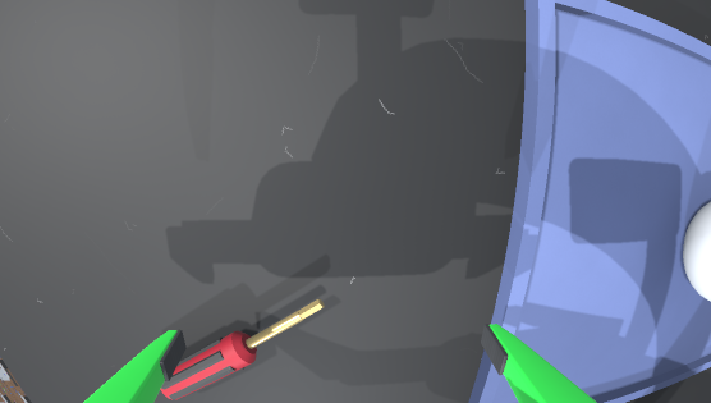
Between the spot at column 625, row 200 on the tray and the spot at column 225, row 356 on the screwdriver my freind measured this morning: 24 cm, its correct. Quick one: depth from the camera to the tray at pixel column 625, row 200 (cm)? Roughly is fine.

18 cm

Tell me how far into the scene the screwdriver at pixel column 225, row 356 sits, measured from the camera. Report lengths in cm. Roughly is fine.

17 cm

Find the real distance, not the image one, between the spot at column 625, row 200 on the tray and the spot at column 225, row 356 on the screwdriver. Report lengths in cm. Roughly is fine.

24 cm

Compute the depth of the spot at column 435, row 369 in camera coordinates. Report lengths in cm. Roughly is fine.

20 cm

